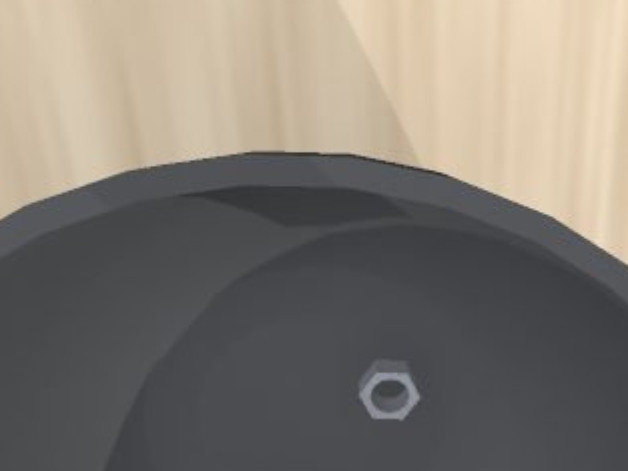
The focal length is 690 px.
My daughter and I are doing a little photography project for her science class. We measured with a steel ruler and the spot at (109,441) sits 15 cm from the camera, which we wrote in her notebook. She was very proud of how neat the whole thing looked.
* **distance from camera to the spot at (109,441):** 15 cm
